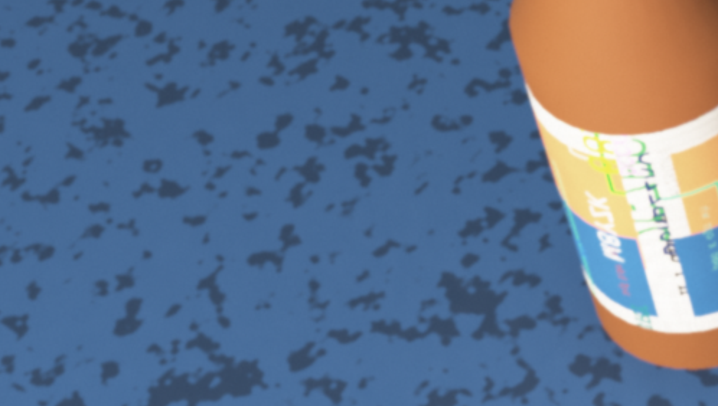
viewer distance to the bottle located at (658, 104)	0.582 meters
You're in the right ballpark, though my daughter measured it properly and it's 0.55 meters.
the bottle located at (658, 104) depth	0.55 meters
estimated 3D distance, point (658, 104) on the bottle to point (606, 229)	0.046 meters
